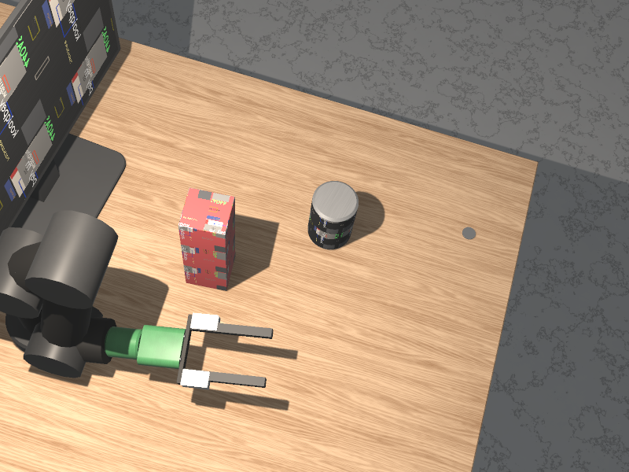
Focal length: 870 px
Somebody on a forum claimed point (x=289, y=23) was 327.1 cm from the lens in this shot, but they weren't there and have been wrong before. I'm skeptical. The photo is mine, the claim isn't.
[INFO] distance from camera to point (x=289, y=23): 280.8 cm.
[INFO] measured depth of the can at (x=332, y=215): 136.6 cm.
